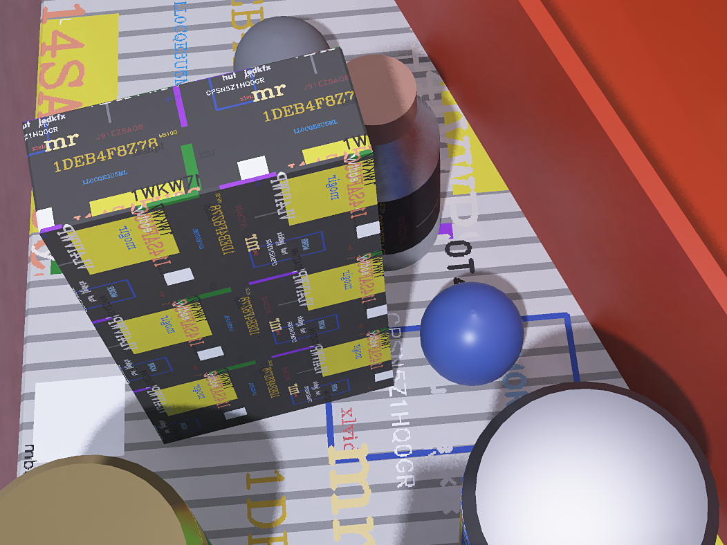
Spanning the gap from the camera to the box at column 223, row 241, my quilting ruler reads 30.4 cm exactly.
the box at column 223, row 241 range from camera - 30.4 cm
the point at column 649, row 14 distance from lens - 47.1 cm
